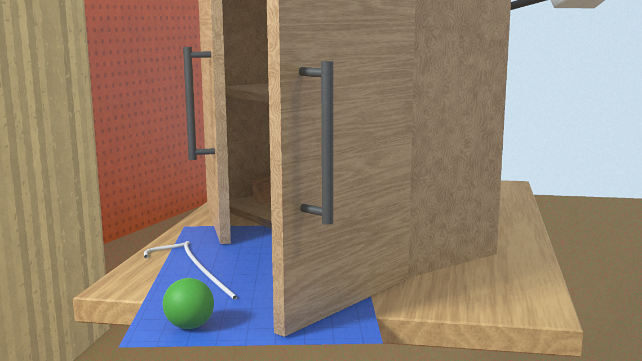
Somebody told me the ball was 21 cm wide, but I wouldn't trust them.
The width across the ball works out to 4.9 cm.
